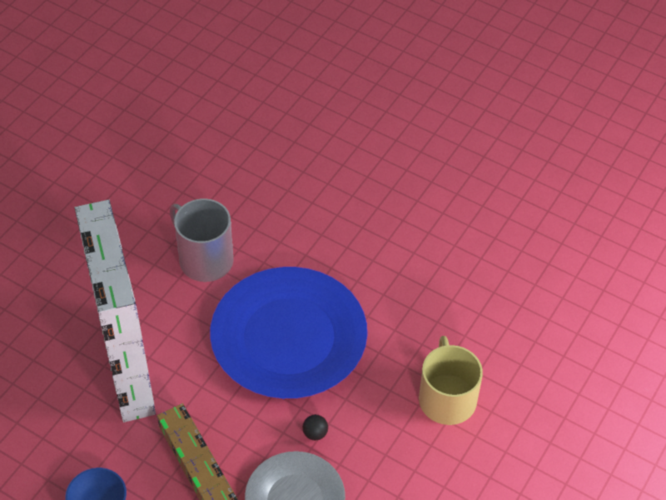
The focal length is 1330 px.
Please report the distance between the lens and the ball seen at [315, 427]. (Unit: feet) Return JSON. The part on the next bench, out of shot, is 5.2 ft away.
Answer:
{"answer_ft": 6.6}
